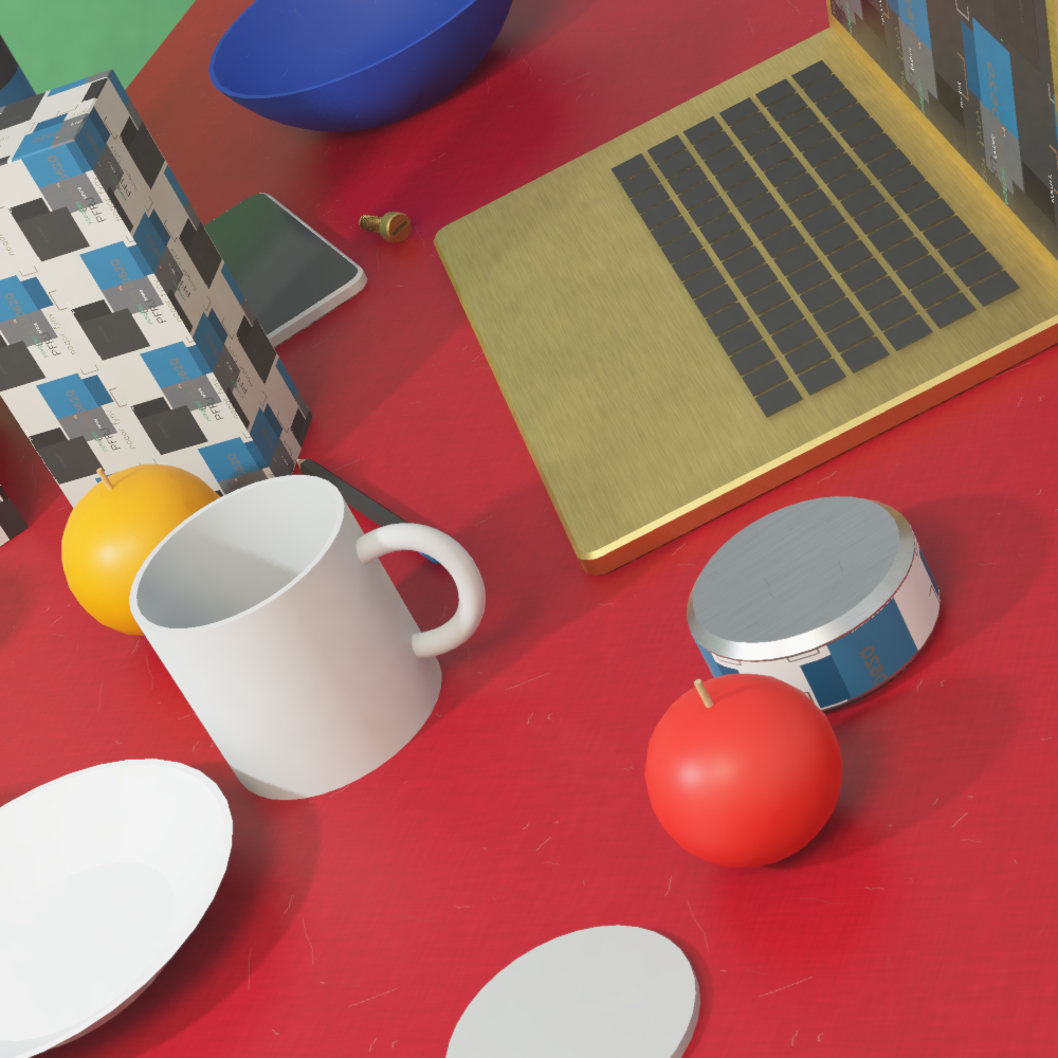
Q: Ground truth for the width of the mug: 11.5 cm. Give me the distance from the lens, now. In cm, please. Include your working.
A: Actual span: about 11.5 cm, as given
Opposite edges: (190, 702), (447, 535)
Apparent span = sqrt((447 - 190)^2 + (702 - 535)^2) = 306 px
Focal length: about 2900 px
Distance = focal length * actual span / apparent span = 2900 * 11.5 / 306 = 109.0 cm
